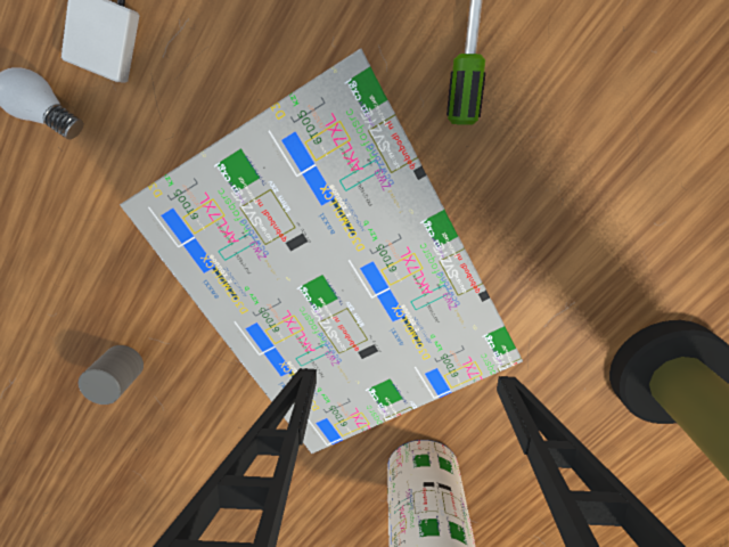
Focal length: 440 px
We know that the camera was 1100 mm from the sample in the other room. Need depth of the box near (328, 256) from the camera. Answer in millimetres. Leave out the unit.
265
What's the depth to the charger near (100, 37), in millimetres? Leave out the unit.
283
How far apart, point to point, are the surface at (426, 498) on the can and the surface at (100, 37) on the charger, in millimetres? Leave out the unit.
398
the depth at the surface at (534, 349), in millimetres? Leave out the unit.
371
